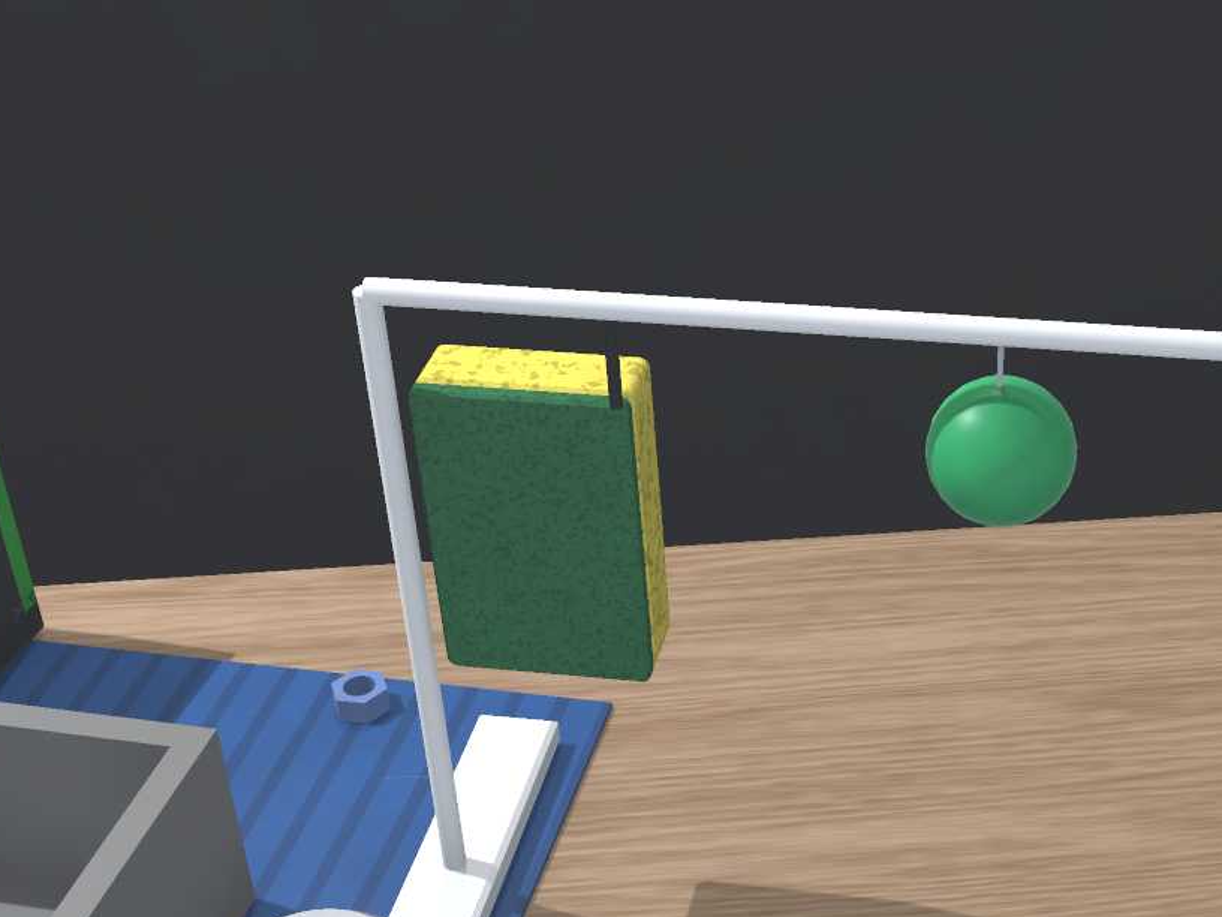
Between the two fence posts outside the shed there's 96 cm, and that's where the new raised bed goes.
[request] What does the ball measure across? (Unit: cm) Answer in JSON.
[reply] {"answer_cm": 4.2}
